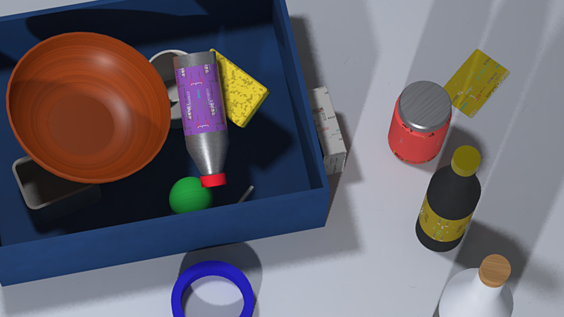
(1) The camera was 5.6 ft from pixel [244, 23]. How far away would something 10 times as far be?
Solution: 56 ft
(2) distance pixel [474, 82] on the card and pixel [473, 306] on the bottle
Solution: 1.3 ft
